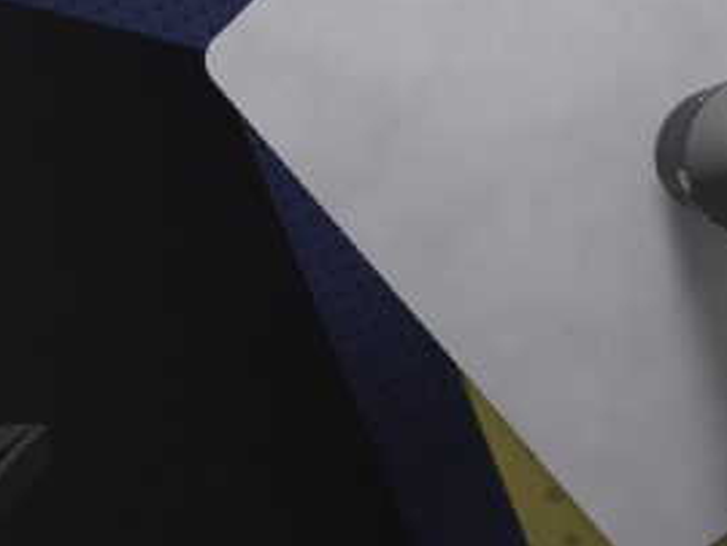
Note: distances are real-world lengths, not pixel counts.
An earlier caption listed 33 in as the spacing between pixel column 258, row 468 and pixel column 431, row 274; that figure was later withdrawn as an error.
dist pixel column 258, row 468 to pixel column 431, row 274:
24.4 in
